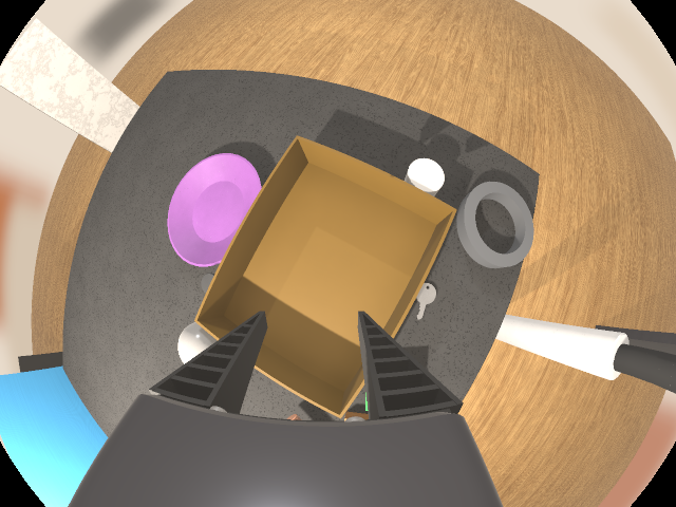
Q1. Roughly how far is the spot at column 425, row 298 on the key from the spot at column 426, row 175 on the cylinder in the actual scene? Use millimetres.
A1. 135 millimeters

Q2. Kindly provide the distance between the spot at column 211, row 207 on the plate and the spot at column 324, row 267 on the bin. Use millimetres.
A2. 183 millimeters

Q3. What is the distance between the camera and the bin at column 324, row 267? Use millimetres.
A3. 275 millimeters

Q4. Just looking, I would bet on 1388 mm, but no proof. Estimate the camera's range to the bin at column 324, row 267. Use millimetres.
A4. 275 millimeters

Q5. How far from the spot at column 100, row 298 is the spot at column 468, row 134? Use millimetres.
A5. 727 millimeters

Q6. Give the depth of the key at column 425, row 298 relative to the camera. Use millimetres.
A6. 258 millimeters

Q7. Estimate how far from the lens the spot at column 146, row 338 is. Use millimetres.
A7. 293 millimeters

